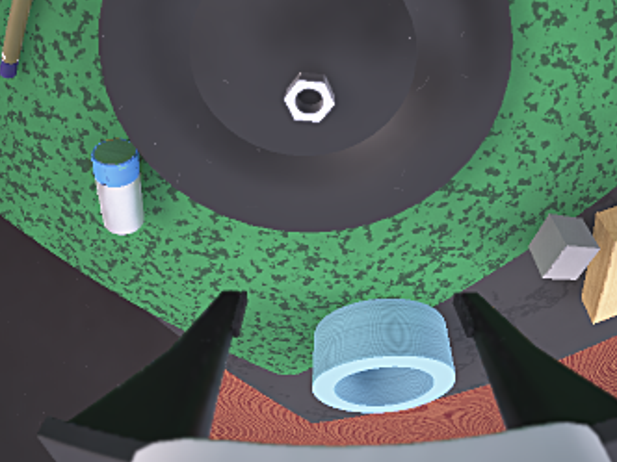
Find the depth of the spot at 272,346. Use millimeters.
346 millimetres
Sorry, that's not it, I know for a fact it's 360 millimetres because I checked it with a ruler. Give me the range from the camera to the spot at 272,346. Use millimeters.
360 millimetres
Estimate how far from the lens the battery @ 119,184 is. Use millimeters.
206 millimetres
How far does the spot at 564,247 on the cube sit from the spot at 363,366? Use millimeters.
156 millimetres
